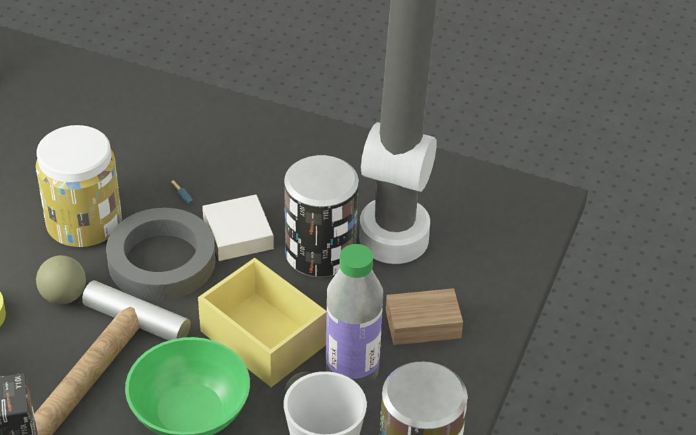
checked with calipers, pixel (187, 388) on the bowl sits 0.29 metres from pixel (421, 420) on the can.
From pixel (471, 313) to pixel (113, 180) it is 0.43 metres.
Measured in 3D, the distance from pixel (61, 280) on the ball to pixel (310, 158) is 0.3 metres.
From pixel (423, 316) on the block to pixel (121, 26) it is 1.72 metres.
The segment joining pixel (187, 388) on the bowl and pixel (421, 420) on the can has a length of 0.29 metres.
